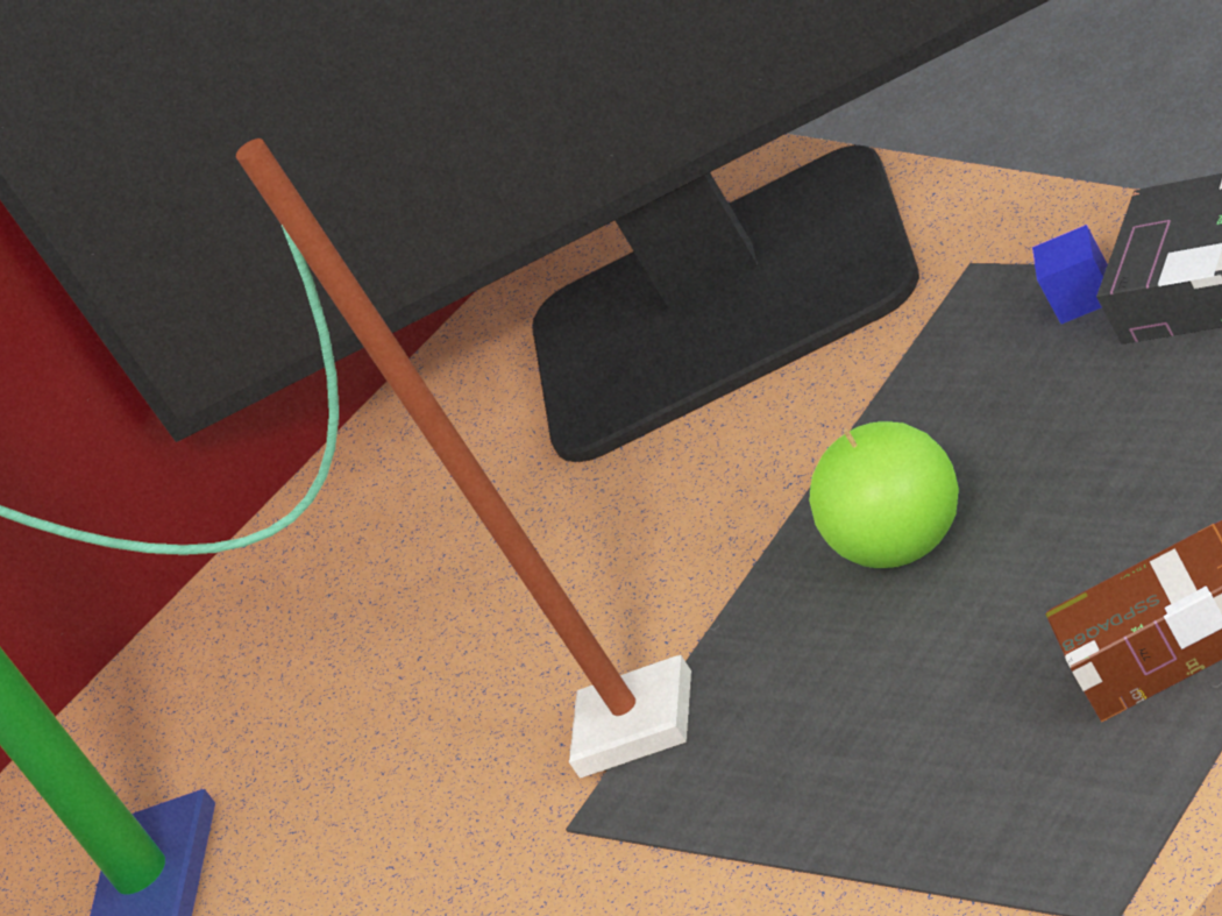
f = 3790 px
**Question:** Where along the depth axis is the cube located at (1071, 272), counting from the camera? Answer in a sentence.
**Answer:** The cube located at (1071, 272) sits 1.9 m from the camera.

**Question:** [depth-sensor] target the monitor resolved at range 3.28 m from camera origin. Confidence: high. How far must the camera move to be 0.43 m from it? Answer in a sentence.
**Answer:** Going by the figure you gave, it's 2.85 m.

